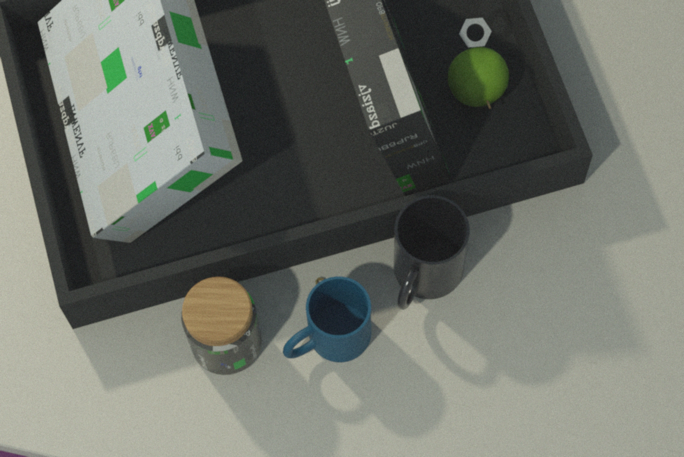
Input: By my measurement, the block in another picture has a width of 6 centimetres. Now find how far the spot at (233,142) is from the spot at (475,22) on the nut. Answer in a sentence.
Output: The vector from the spot at (475,22) on the nut to the spot at (233,142) has a length of 32 centimetres.
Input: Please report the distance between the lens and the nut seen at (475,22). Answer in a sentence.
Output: The nut seen at (475,22) has a depth from the camera of 168 centimetres.
